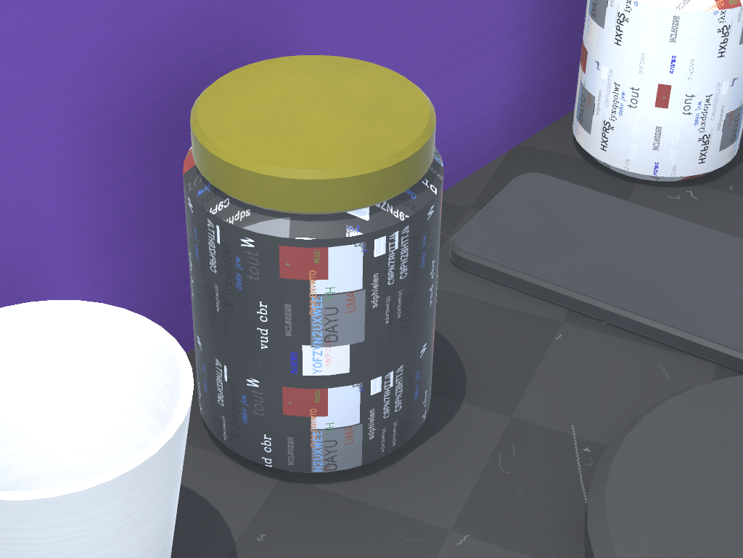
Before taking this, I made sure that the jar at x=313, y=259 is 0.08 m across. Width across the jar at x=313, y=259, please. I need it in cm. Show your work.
Actual size = 8.0 cm (given)
No estimate is needed, so the answer is 8.0 cm.
